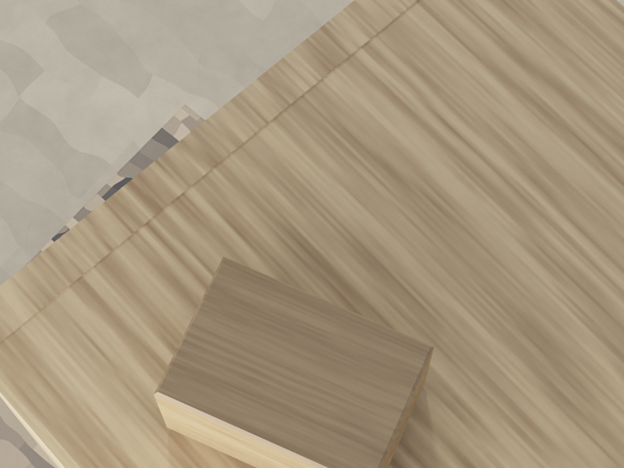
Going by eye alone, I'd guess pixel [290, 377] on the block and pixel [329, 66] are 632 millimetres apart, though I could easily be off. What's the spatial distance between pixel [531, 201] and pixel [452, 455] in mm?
101
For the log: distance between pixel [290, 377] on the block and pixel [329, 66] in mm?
144
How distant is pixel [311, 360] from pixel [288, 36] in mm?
1687
